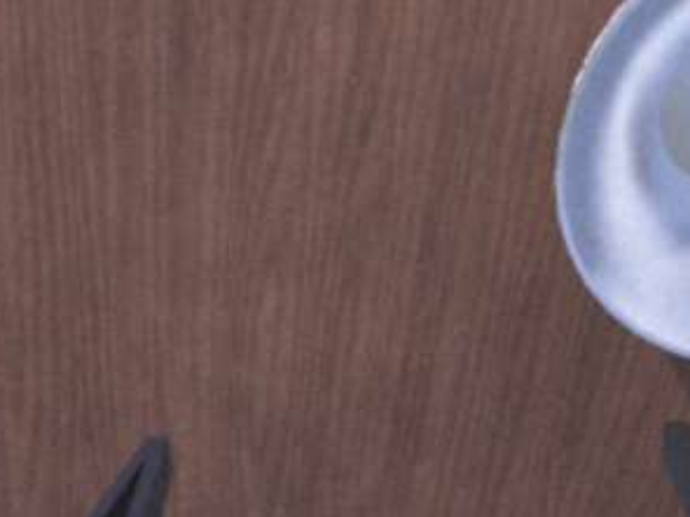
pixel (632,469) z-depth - 52 centimetres
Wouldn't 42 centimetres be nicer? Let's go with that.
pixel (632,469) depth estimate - 52 centimetres
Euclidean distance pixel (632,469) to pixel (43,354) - 33 centimetres
